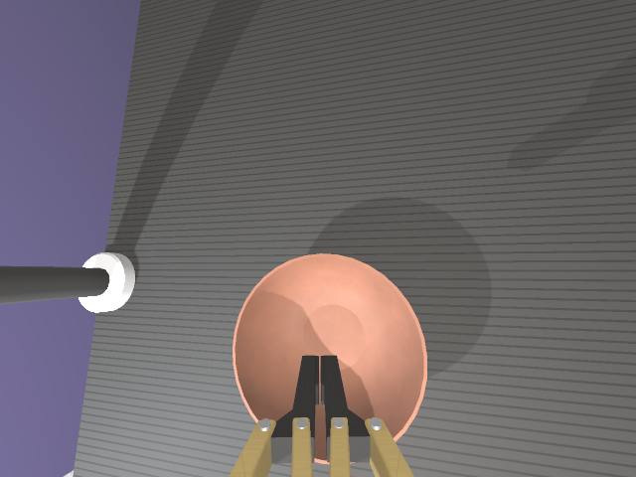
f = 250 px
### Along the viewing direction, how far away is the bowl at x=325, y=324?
around 31.3 centimetres

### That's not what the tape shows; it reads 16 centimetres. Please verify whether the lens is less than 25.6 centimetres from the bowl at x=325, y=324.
yes

